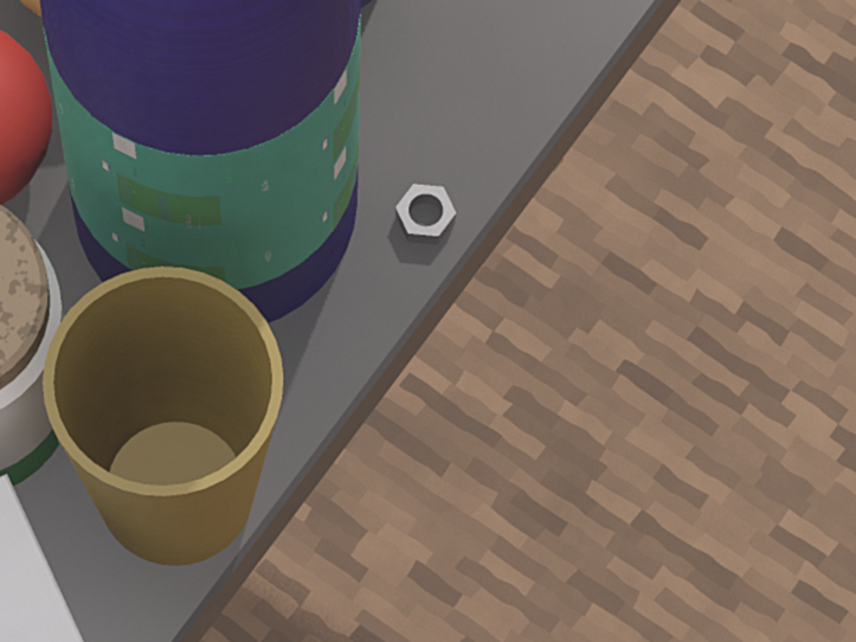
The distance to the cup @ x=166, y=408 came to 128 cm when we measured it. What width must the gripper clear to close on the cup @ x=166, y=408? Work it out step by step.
Distance from the camera = 128.0 cm (from the question)
Edge pixels: (43, 380), (269, 443)
Span in the image = sqrt((269 - 43)^2 + (443 - 380)^2) = 235 px
Focal length: about 4580 px
Real span = distance from the camera * span in the image / focal length = 128.0 * 235 / 4580 = 6.6 cm
